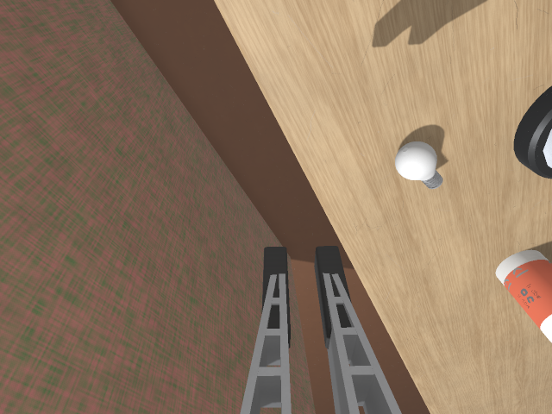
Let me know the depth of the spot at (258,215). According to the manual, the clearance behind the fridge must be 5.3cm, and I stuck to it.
132.3cm
